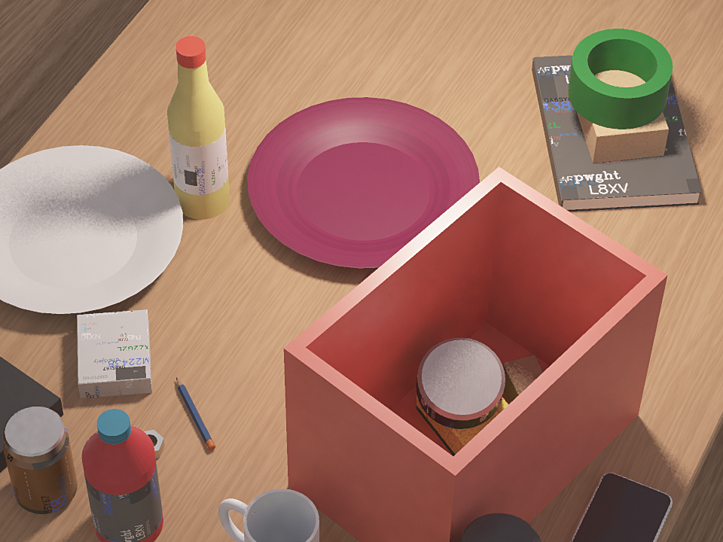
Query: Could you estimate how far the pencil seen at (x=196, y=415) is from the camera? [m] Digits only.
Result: 1.9
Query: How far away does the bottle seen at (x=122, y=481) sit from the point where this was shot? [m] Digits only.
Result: 1.72
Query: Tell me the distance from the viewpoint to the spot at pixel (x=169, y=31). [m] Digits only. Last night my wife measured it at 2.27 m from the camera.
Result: 2.27
